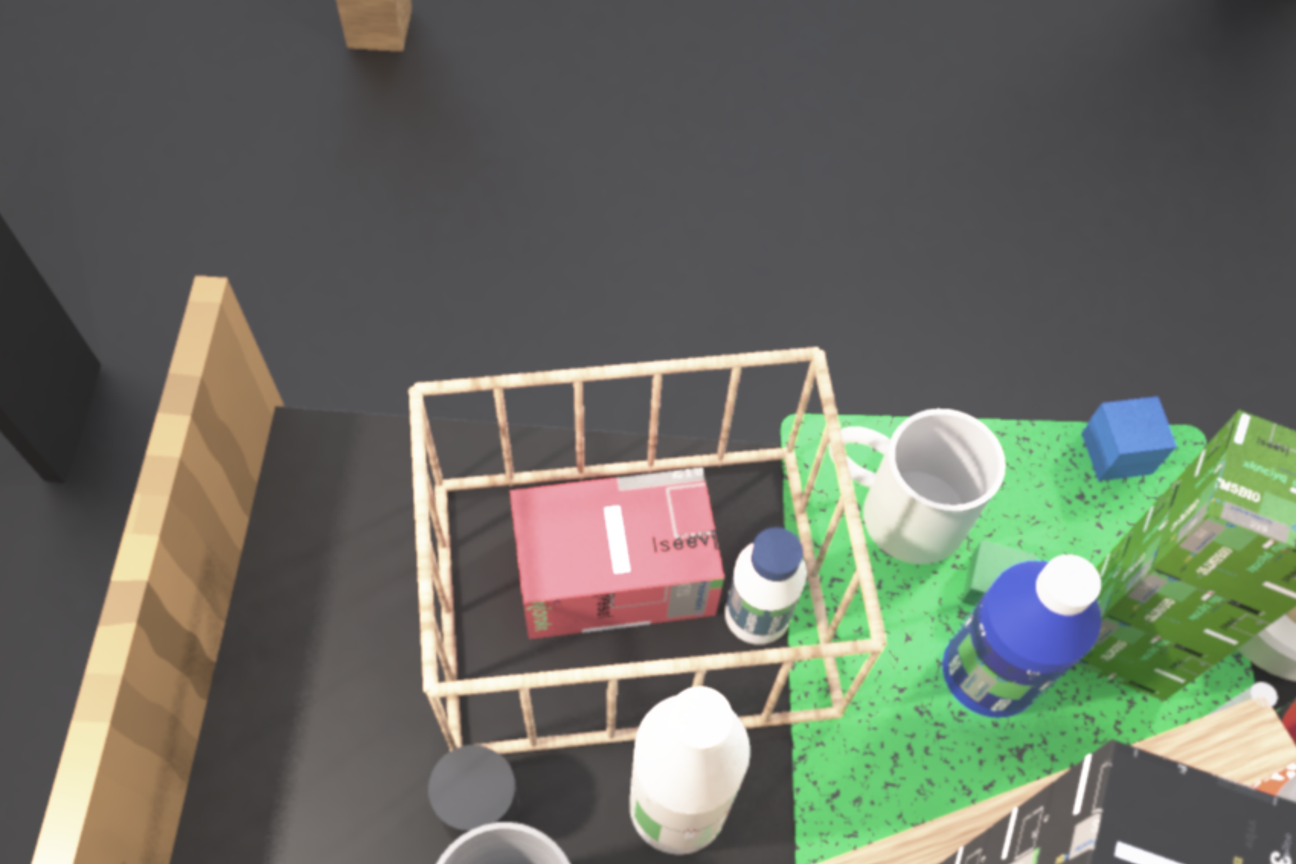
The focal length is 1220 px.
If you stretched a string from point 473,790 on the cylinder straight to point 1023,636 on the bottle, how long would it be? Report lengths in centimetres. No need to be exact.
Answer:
33 cm
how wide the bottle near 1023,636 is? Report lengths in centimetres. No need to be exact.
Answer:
6 cm
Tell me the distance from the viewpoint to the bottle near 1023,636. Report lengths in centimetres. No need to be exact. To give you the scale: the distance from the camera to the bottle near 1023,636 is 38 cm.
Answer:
38 cm
